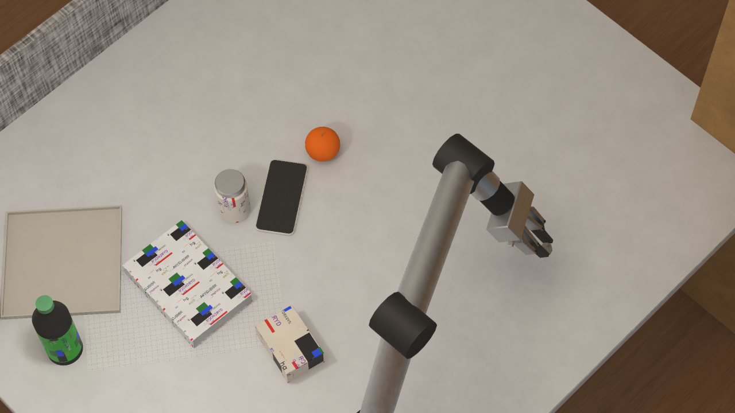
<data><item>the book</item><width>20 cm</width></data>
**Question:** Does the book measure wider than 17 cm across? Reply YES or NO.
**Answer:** YES

